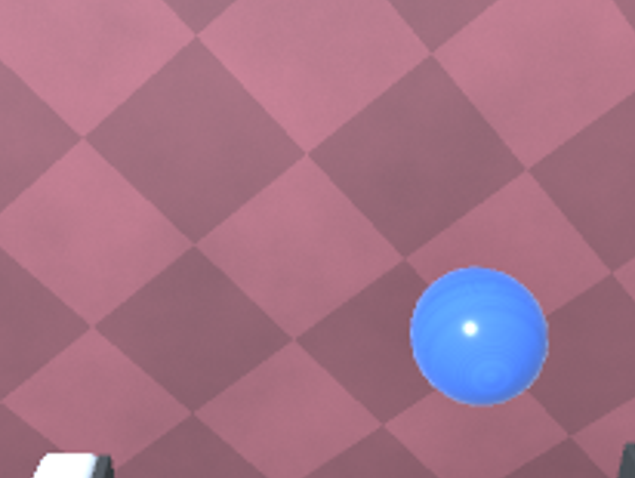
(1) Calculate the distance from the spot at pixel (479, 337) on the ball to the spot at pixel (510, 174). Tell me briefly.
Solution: Somewhere around 5 centimeters.
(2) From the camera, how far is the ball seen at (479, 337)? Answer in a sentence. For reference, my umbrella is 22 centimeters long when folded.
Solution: I'd say 20 centimeters.
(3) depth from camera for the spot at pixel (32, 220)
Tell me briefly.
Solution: 23 centimeters.
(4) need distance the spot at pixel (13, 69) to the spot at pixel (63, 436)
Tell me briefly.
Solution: About 13 centimeters apart.
